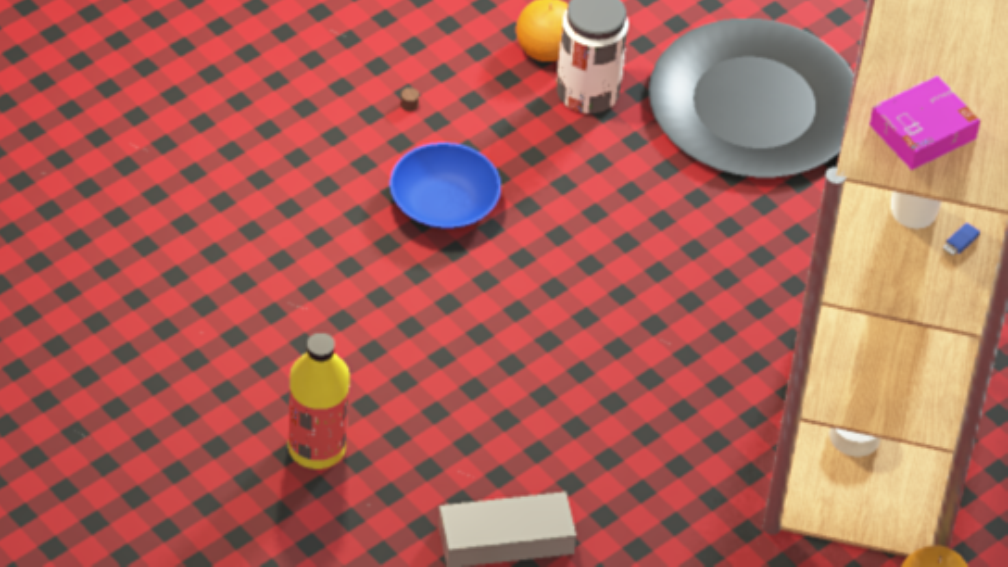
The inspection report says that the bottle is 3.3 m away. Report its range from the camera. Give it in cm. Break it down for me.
Distance ≈ 330.0 cm (given)
There's nothing to calculate: the depth is 330.0 cm.
